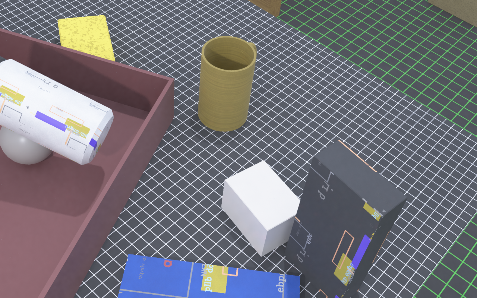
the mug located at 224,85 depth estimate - 29.6 inches
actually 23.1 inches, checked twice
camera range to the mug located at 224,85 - 23.1 inches
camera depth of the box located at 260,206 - 20.6 inches
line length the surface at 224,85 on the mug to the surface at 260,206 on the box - 5.4 inches
